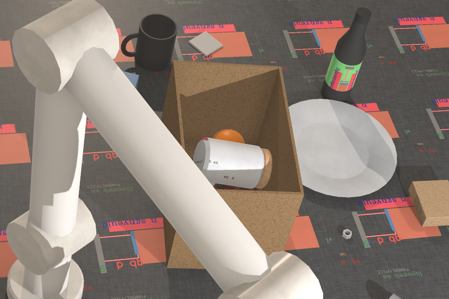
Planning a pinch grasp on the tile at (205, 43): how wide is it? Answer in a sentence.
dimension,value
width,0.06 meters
For the tile at (205, 43), the width is 0.06 meters.
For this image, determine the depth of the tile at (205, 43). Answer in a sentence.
Measured from the camera, the tile at (205, 43) is 2.85 meters away.
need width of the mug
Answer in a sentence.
The width across the mug works out to 0.13 meters.
